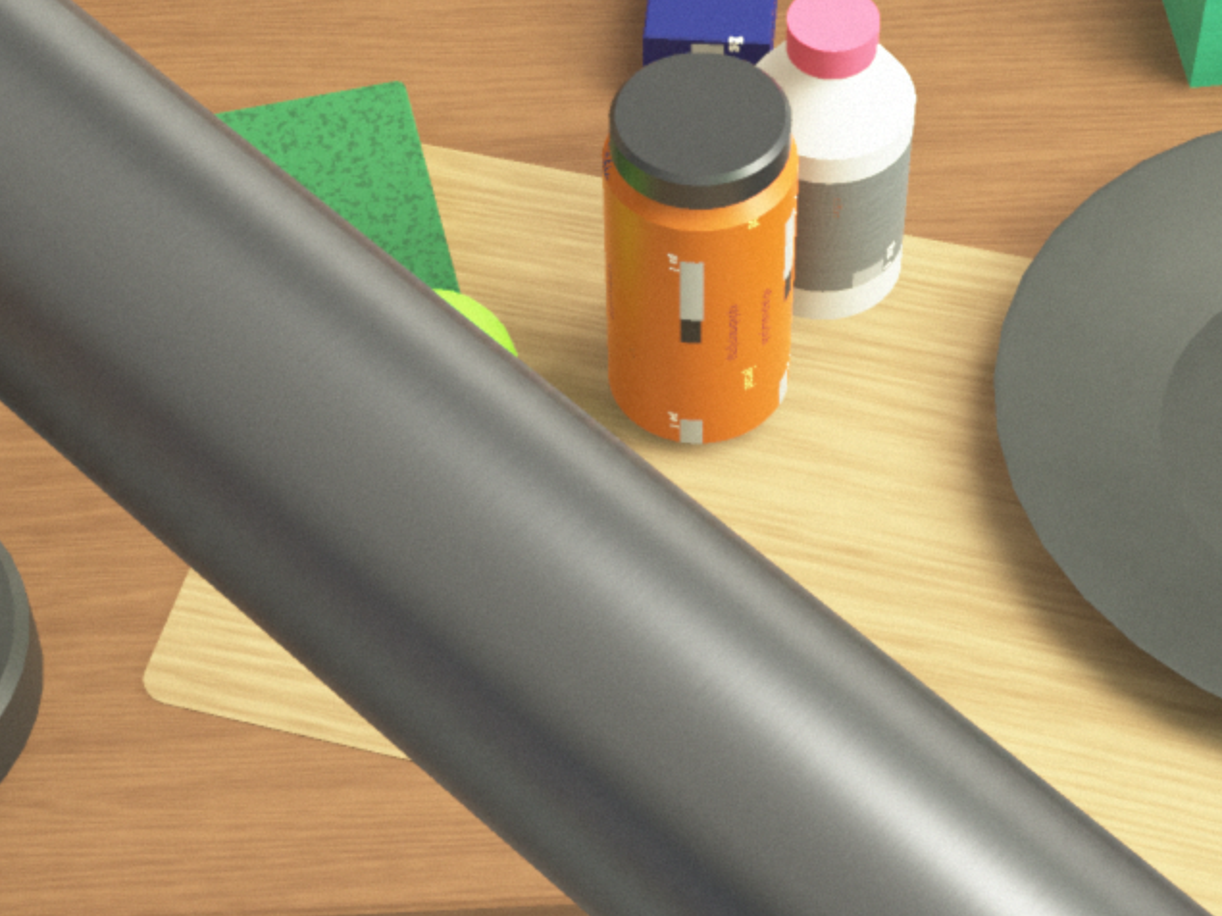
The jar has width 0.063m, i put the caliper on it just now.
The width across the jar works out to 0.063m.
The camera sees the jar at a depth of 0.992m.
